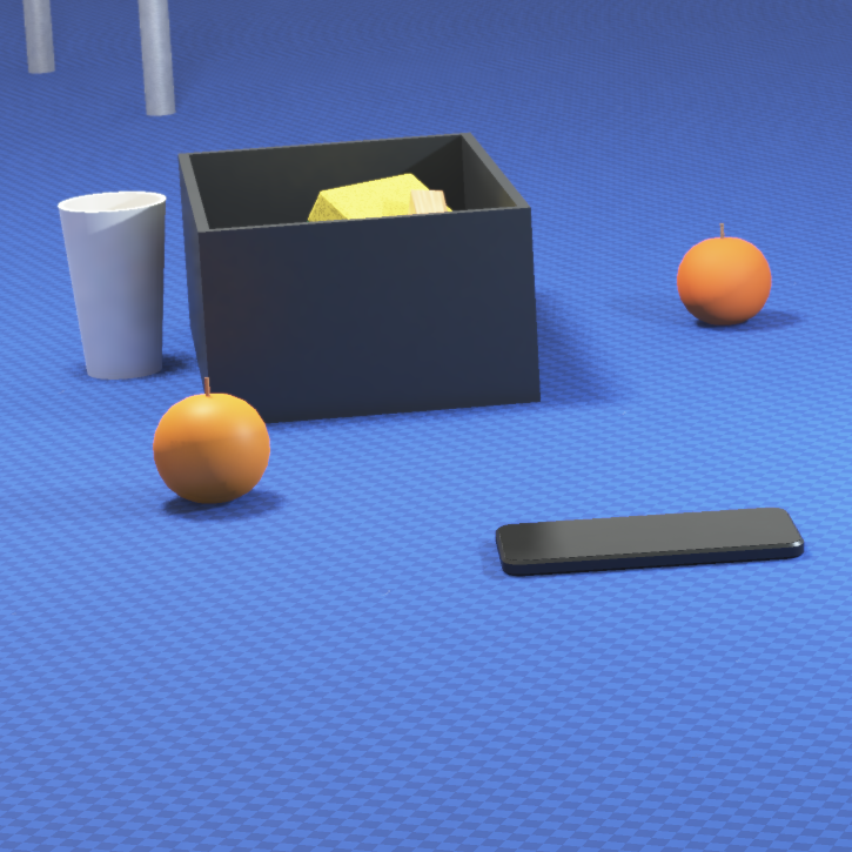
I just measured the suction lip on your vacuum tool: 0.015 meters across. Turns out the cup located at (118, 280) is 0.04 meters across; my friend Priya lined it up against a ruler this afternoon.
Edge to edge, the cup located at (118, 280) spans 0.04 meters.
